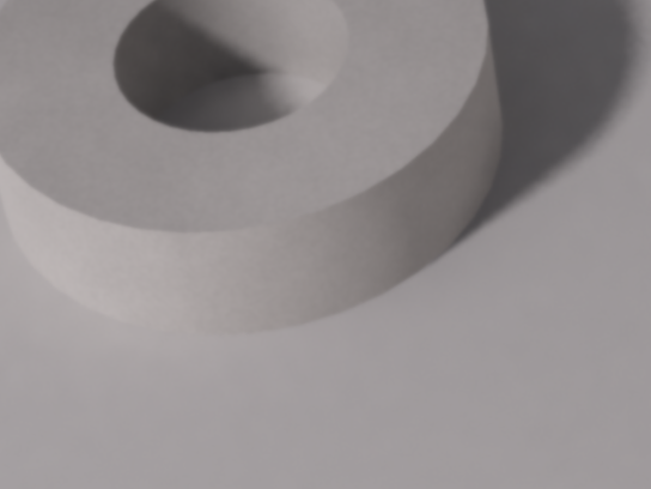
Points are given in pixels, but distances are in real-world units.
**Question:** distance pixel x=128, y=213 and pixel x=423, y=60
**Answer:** 1.8 inches

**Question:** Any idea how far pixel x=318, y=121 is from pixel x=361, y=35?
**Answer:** 0.7 inches

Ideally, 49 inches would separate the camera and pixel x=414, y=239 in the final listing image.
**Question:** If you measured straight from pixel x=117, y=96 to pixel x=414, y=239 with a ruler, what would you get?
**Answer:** 1.8 inches

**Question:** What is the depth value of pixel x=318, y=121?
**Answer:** 22.7 inches

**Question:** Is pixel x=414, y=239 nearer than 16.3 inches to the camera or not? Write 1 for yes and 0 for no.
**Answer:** 0

